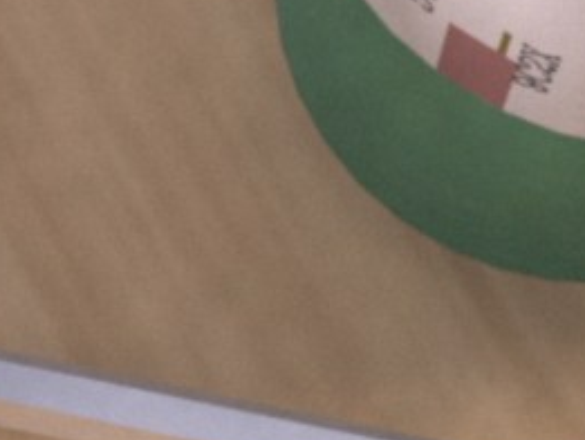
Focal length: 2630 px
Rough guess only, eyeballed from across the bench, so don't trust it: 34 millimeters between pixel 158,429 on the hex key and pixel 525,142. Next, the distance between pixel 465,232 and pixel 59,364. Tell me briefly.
It's about 39 millimeters.
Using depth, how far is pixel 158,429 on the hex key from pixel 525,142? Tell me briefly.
My estimate is 45 millimeters.
